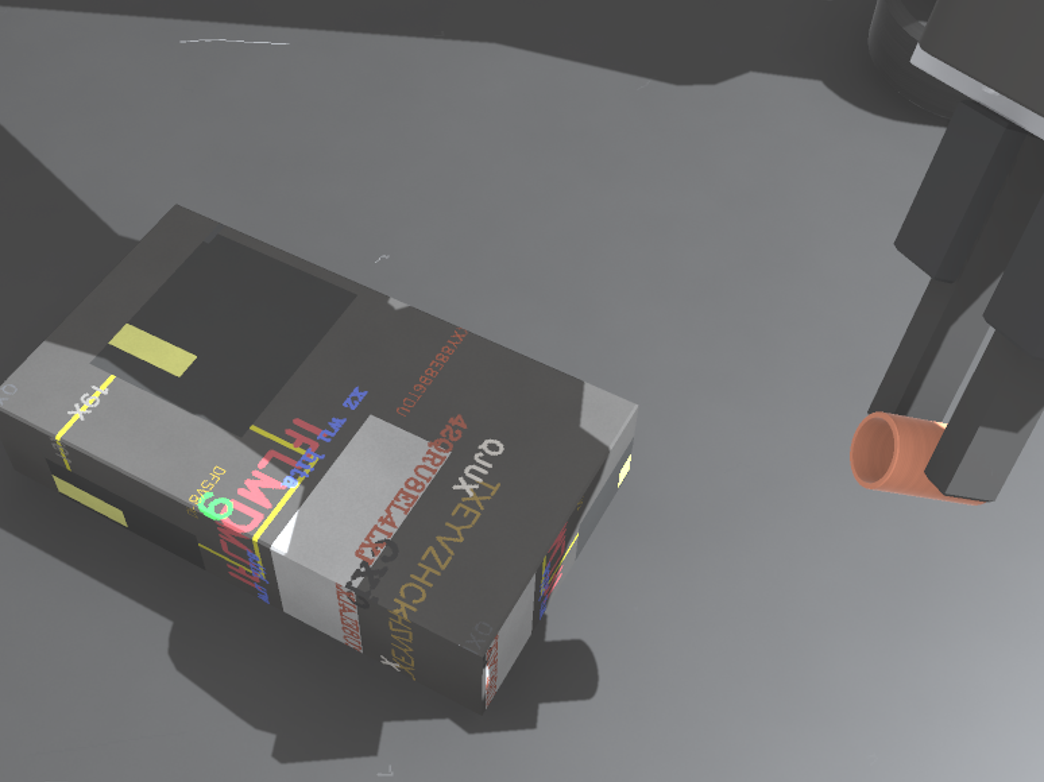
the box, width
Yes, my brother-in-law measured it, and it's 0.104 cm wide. That 0.104 cm doesn't fit this picture. I'd estimate 0.104 m.
